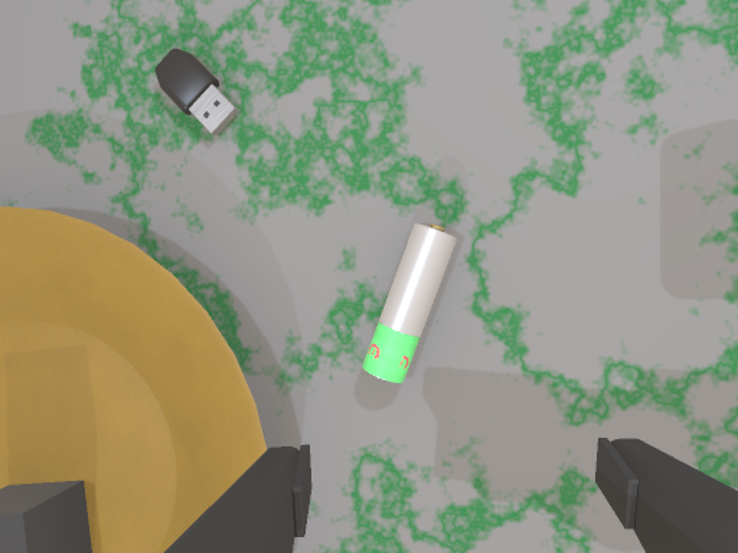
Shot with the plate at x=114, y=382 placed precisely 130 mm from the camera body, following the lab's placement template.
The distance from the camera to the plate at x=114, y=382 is 130 mm.
